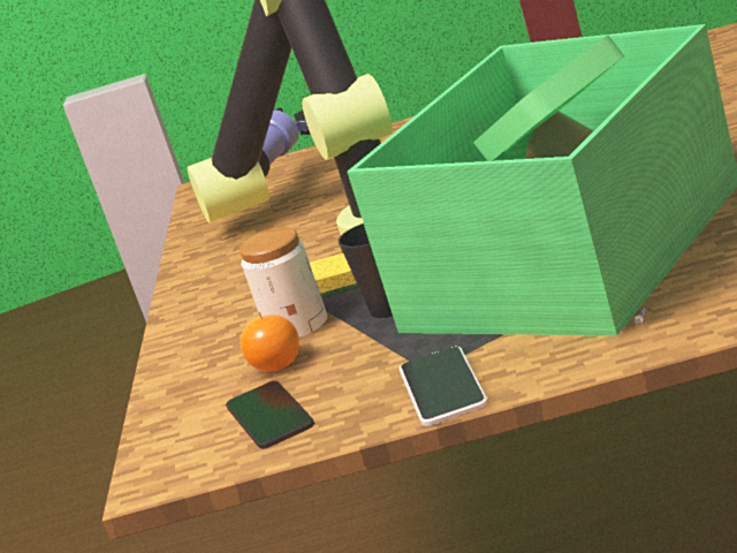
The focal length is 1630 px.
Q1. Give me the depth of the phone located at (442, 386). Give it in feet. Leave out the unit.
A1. 6

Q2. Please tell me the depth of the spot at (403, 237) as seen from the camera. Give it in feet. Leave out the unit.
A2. 6.3

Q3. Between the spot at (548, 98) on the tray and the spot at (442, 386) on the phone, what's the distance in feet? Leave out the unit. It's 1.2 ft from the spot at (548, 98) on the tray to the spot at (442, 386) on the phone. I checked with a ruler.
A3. 1.2

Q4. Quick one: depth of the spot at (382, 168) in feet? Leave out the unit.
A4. 6.2

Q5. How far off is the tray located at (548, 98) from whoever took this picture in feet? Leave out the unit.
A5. 6.2

